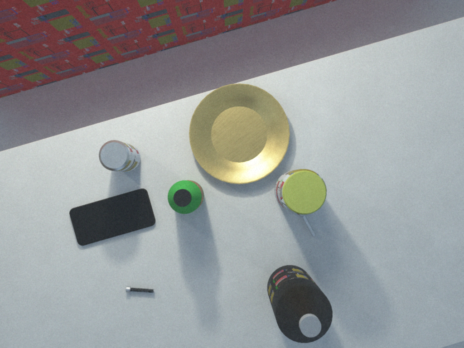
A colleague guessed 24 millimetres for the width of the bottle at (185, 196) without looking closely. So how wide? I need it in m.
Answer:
0.062 meters
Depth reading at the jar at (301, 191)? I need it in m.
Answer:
1.027 meters
